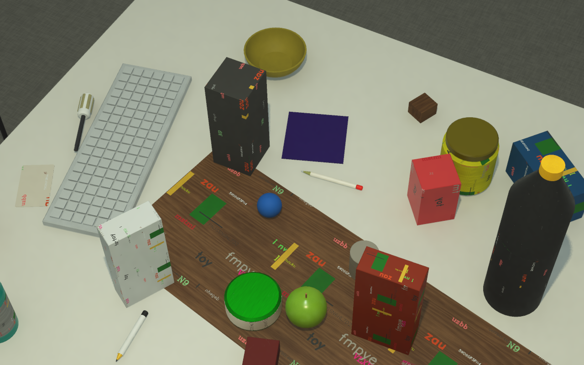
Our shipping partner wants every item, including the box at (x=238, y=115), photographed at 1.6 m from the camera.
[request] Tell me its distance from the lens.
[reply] 1.52 m
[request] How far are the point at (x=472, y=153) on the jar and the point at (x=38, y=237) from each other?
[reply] 0.69 m
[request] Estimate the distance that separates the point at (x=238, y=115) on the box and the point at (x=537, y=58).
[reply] 1.67 m
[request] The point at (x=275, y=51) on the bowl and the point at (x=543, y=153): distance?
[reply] 0.53 m
